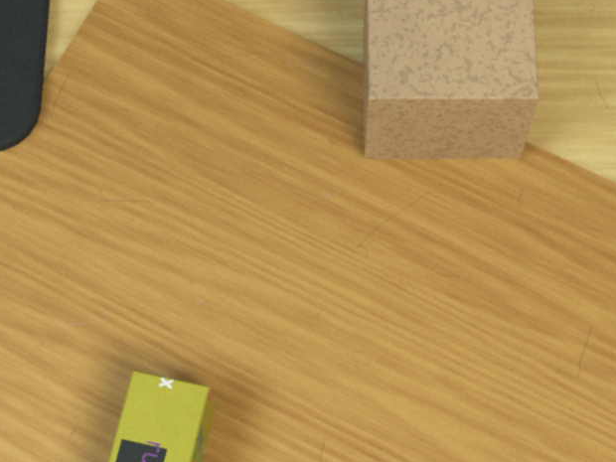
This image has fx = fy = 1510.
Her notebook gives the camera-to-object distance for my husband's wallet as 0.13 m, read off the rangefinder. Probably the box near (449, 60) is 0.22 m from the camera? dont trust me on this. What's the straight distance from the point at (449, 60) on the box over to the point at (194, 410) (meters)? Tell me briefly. Close to 0.209 m.
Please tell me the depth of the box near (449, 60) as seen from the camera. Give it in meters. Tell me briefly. Depth: 0.734 m.
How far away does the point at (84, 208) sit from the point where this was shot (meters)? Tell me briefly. Depth: 0.791 m.
